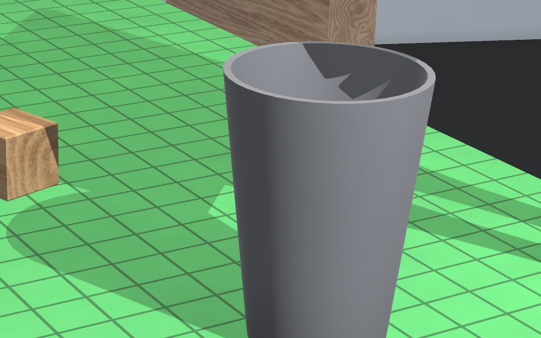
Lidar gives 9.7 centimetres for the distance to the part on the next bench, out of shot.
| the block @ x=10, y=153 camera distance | 72.4 centimetres |
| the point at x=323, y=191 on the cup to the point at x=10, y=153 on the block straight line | 23.1 centimetres |
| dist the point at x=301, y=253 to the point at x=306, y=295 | 1.8 centimetres |
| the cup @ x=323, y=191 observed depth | 54.7 centimetres |
